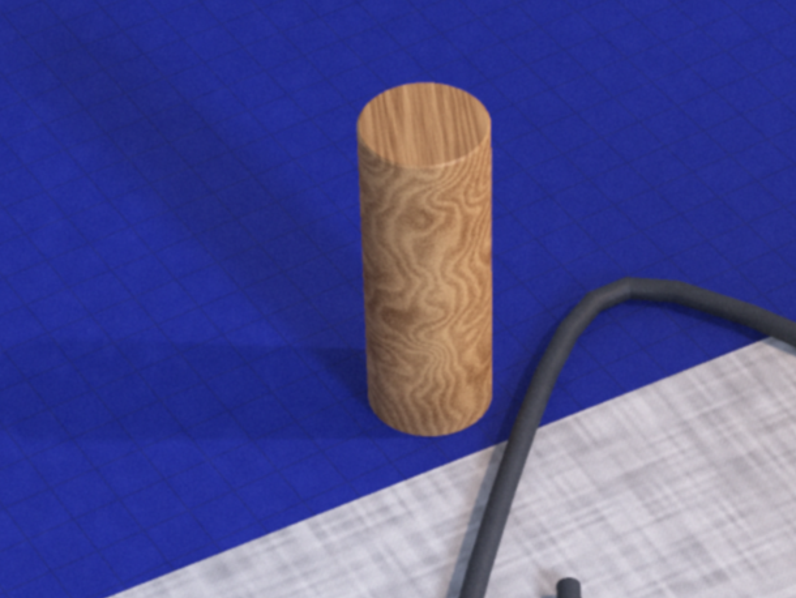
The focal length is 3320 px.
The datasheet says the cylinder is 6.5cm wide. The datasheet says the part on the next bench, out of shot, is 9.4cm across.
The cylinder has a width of 6.5cm.
